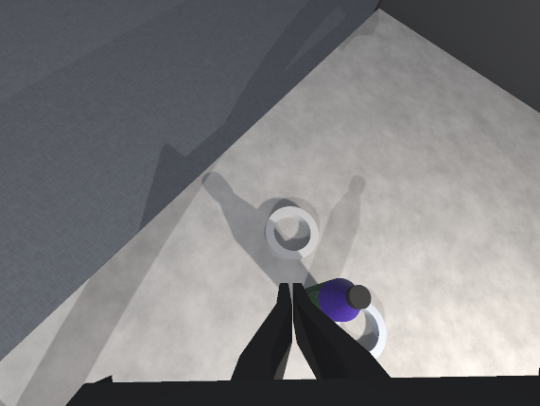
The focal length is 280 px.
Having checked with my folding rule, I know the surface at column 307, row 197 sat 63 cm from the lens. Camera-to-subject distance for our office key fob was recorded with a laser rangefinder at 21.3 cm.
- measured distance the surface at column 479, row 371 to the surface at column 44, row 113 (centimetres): 194.6
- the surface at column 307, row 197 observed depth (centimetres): 63
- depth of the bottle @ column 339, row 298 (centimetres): 39.3
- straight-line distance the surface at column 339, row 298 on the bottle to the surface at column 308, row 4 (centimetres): 240.1
